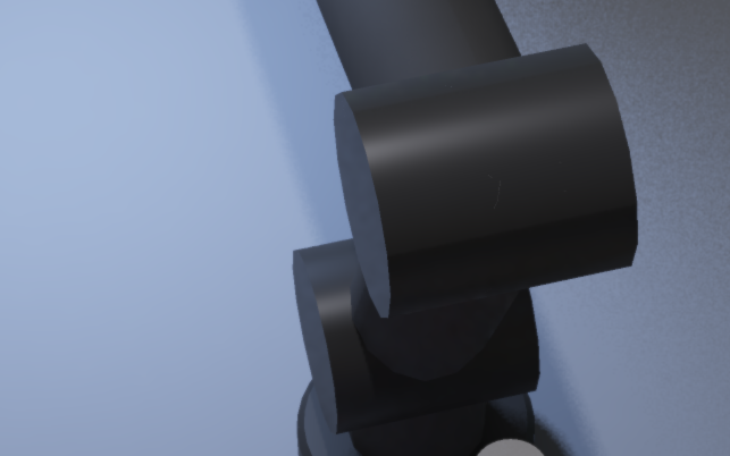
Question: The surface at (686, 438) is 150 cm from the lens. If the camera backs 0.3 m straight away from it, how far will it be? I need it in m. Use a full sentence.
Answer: That would be 1.8 m.

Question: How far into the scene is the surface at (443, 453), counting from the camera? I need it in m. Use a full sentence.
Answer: The z-distance from the camera to the surface at (443, 453) is 1.44 m.

